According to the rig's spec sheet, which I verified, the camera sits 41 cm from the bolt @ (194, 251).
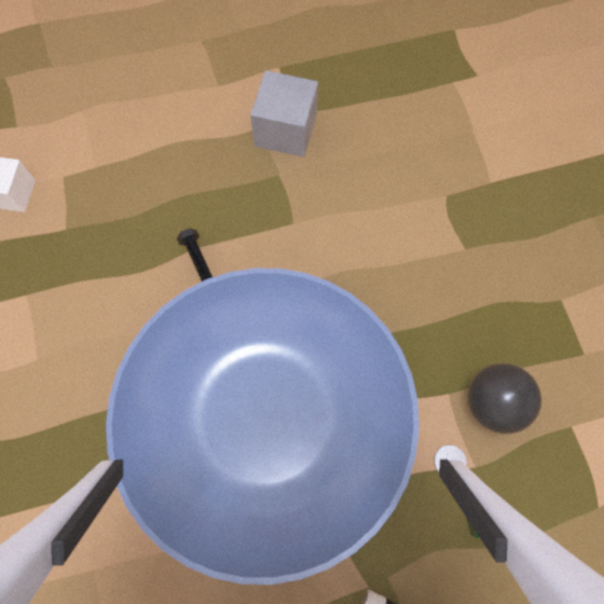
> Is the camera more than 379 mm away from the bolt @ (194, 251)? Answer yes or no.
yes
